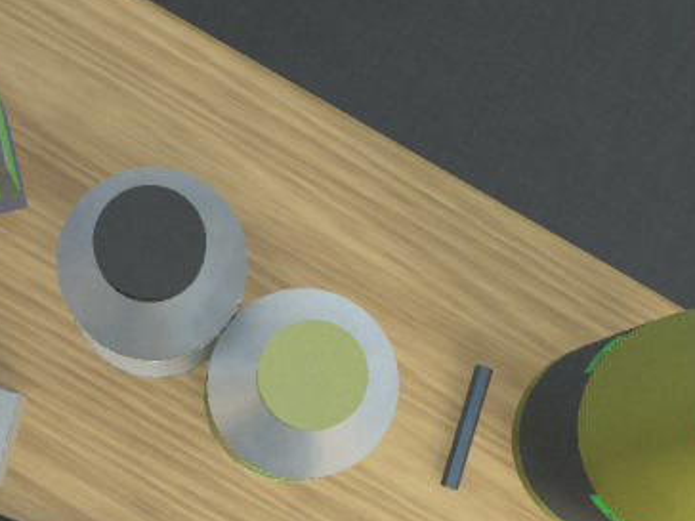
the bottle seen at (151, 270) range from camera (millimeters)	538
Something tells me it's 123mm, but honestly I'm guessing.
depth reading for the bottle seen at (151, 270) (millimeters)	538
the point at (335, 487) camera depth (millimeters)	692
